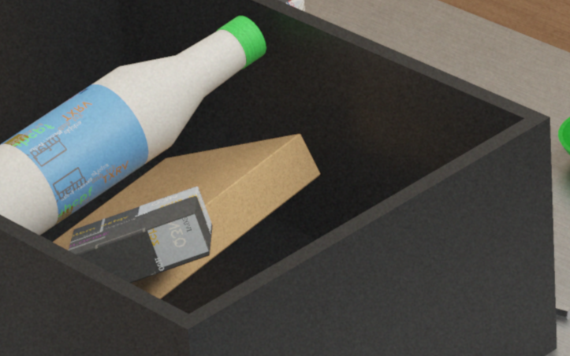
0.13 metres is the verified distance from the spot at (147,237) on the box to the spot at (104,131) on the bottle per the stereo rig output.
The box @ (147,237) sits 2.72 metres from the camera.
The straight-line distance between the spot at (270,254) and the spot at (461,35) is 0.44 metres.
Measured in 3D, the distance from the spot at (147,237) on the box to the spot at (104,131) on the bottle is 0.13 metres.
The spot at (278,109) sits 3 metres from the camera.
